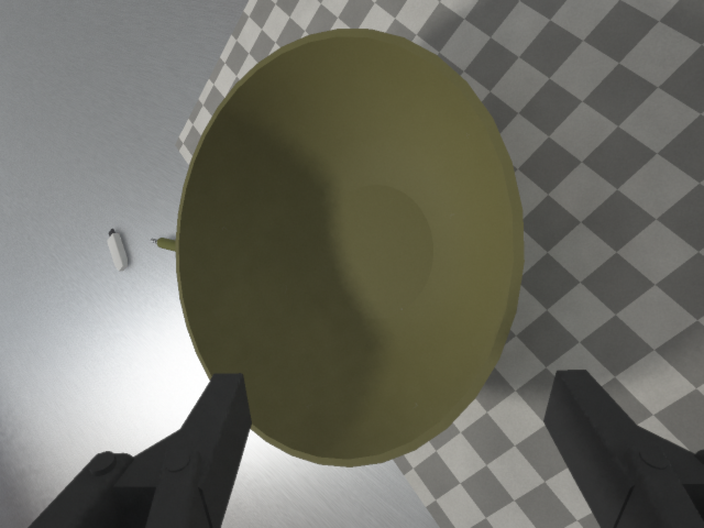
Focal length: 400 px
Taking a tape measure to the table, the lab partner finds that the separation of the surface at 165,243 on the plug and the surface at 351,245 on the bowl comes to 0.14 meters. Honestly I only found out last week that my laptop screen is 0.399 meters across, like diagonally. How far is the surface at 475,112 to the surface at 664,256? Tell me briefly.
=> I get 0.076 meters.
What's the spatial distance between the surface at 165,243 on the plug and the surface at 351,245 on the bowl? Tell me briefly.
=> 0.14 meters, as you mentioned.
